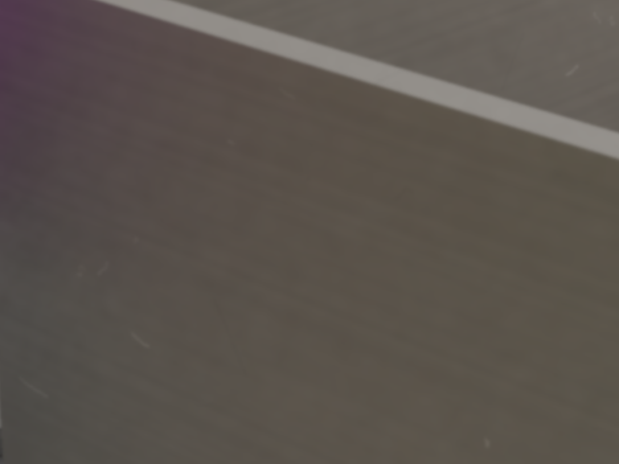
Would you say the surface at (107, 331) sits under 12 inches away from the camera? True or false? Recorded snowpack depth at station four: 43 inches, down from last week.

False.

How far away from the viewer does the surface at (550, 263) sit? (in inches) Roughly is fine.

14

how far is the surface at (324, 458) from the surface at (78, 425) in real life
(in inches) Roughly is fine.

3

